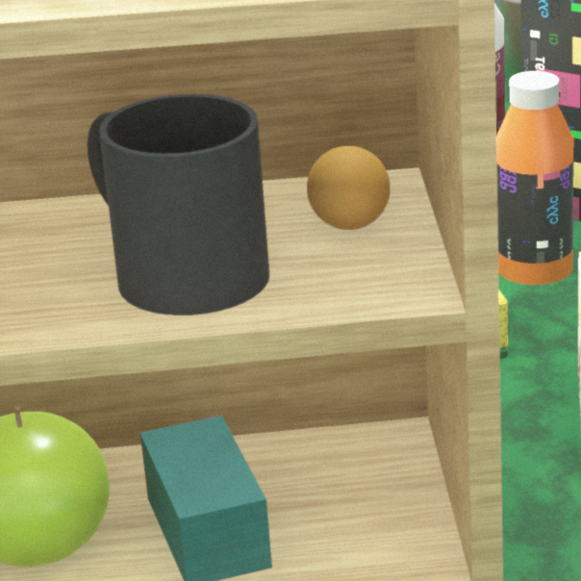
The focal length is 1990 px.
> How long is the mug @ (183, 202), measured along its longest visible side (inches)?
4 inches.
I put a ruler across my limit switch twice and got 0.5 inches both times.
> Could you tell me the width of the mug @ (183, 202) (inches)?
2.6 inches.
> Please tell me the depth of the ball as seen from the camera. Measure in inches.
36.5 inches.
